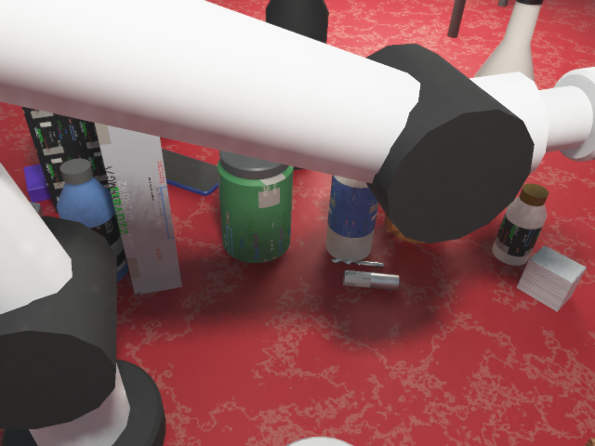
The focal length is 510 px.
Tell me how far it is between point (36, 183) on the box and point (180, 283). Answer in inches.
Around 11.4 inches
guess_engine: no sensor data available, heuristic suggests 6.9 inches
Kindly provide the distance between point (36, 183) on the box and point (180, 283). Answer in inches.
Around 11.4 inches
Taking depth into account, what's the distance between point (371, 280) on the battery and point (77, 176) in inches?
Around 13.6 inches
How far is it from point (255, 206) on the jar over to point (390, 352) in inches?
Around 8.6 inches
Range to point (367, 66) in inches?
Around 11.8 inches
